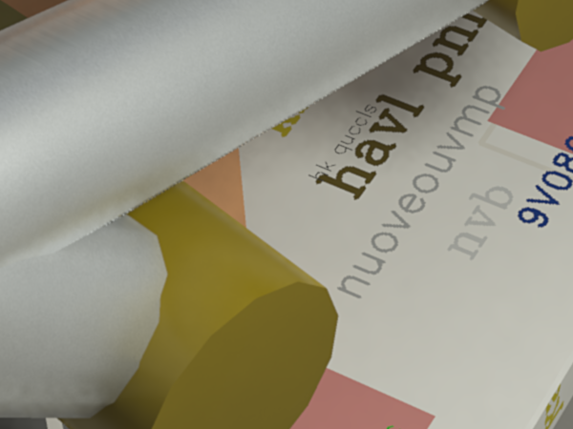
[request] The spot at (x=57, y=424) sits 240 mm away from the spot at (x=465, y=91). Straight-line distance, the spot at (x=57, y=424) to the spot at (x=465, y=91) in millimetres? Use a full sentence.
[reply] A straight line from the spot at (x=57, y=424) to the spot at (x=465, y=91) would be 240 mm long.
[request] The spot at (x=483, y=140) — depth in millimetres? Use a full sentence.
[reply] The distance between the lens and the spot at (x=483, y=140) is 956 mm.
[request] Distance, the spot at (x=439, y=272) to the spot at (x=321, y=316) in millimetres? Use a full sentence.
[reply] The vector from the spot at (x=439, y=272) to the spot at (x=321, y=316) has a length of 260 mm.
